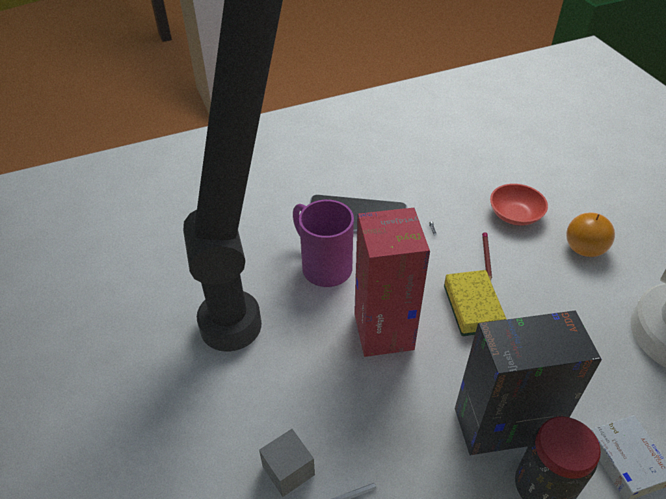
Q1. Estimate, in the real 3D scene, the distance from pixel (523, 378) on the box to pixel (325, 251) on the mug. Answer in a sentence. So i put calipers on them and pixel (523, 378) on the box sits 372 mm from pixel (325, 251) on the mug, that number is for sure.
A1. You said it's 372 mm.

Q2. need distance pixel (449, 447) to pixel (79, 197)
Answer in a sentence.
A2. I get 802 mm.

